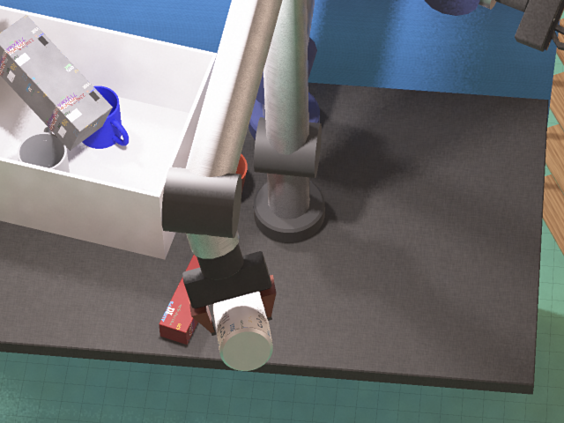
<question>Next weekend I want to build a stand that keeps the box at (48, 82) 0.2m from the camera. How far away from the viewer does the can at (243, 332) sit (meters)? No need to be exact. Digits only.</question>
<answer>3.3</answer>
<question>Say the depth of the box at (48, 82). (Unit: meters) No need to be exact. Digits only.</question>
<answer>3.8</answer>
